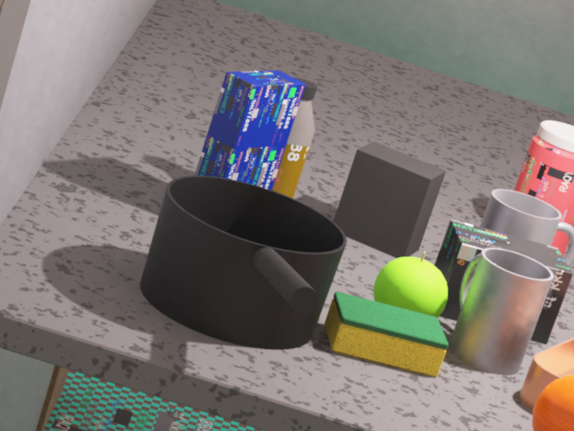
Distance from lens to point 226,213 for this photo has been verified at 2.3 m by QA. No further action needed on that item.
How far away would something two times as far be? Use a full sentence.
That would be 4.6 m.
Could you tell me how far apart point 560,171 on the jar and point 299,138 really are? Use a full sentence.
The Euclidean distance from point 560,171 on the jar to point 299,138 measures 0.4 m.
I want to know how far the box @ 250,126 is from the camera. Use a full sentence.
The scene depth at the box @ 250,126 is 2.42 m.
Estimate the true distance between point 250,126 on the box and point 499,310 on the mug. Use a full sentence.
Going straight from point 250,126 on the box to point 499,310 on the mug covers 0.37 m.
